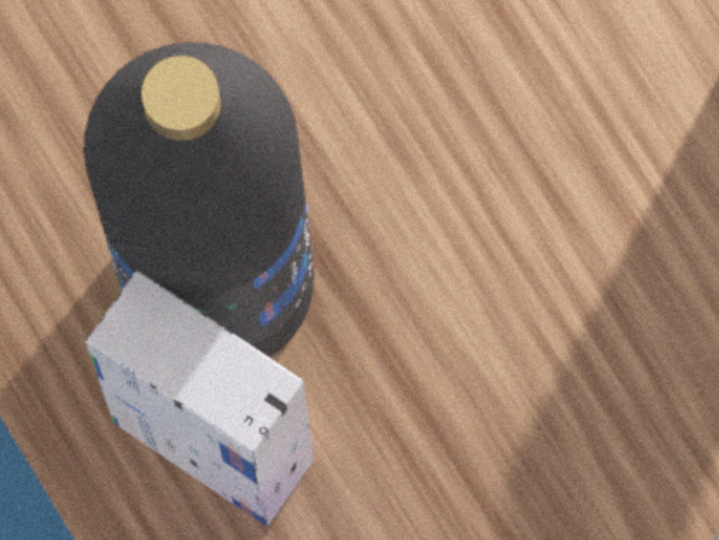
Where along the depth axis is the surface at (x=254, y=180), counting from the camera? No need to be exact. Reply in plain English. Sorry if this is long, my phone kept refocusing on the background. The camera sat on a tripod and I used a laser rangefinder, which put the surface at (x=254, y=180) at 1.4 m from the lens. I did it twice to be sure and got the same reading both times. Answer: In camera coordinates, the surface at (x=254, y=180) has a depth of 1.4 m.
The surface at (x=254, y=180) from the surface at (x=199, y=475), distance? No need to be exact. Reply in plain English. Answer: The distance from the surface at (x=254, y=180) to the surface at (x=199, y=475) is 0.2 m.
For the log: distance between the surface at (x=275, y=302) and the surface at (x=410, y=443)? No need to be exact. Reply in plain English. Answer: The vector from the surface at (x=275, y=302) to the surface at (x=410, y=443) has a length of 0.1 m.
